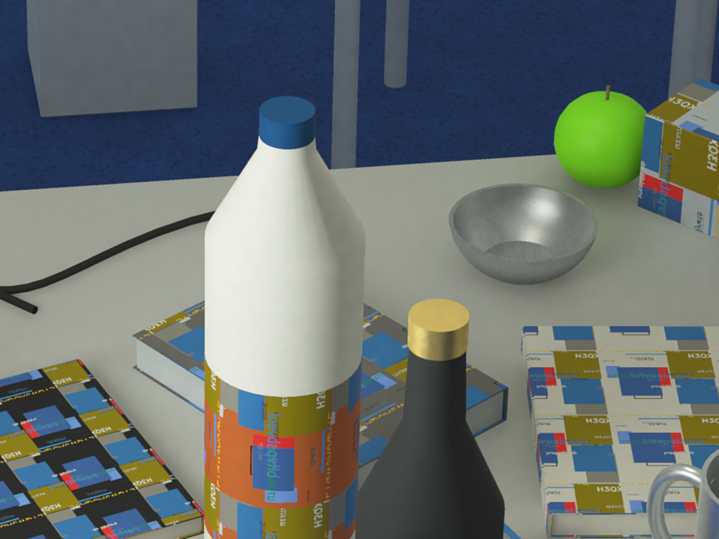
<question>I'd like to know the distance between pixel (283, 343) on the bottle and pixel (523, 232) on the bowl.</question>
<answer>0.48m.</answer>
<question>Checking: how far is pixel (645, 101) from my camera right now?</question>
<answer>4.38m.</answer>
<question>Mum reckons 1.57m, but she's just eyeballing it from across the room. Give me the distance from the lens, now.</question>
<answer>4.38m.</answer>
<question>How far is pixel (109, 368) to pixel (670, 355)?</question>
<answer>0.35m.</answer>
